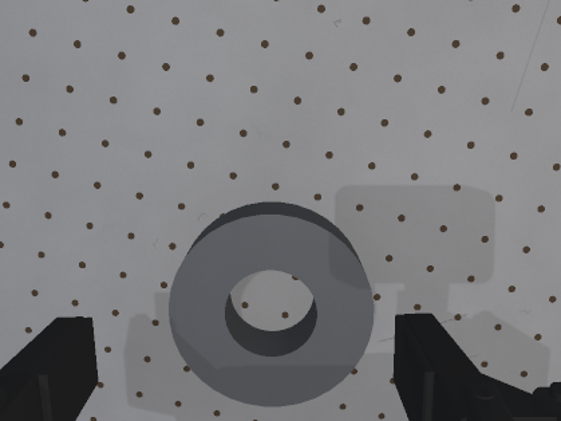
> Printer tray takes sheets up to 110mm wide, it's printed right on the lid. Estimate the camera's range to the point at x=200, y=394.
203mm
